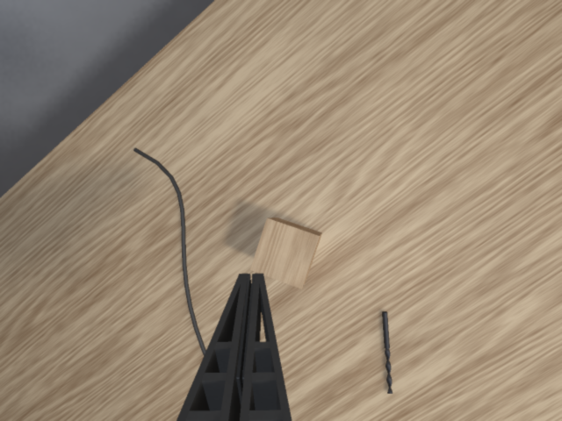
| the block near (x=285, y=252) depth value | 211 mm |
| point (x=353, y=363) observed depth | 239 mm |
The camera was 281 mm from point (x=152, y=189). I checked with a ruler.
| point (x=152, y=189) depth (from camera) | 281 mm |
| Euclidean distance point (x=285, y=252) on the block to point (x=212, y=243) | 79 mm |
